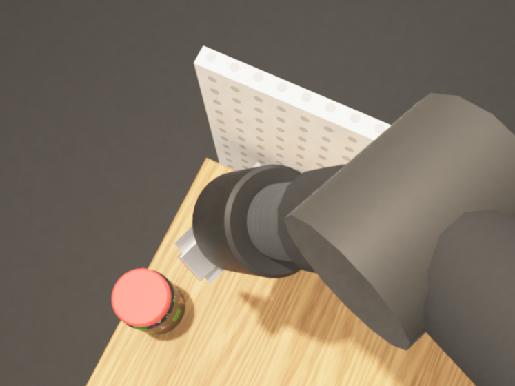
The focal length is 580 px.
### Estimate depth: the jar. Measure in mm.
562 mm

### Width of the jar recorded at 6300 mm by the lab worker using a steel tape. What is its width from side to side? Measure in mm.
That 6300 mm doesn't fit this picture. I'd estimate 58 mm.

